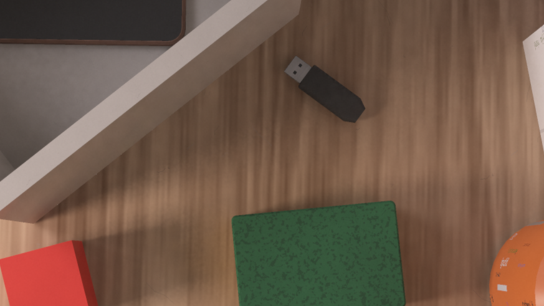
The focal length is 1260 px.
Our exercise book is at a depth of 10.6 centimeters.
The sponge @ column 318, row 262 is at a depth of 70.6 centimeters.
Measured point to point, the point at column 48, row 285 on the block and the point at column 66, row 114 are 10.7 centimeters apart.
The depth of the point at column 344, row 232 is 70.8 centimeters.
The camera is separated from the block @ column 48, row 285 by 69.7 centimeters.
